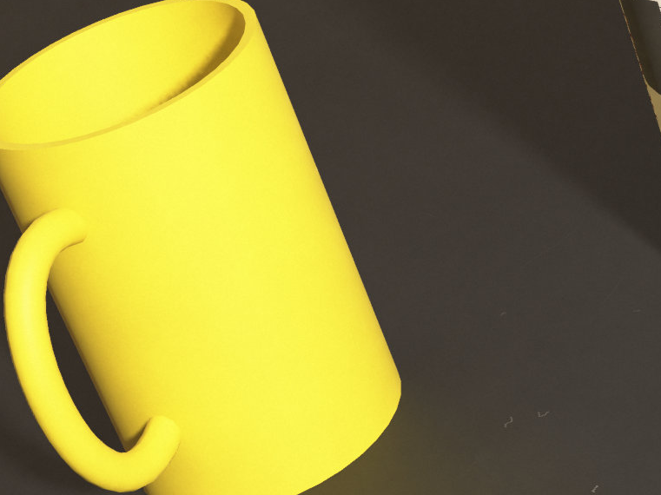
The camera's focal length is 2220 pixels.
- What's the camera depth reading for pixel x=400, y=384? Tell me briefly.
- That's 60.9 cm.
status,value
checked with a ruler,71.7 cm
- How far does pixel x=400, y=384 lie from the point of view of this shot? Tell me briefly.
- The camera is 71.7 cm from pixel x=400, y=384.
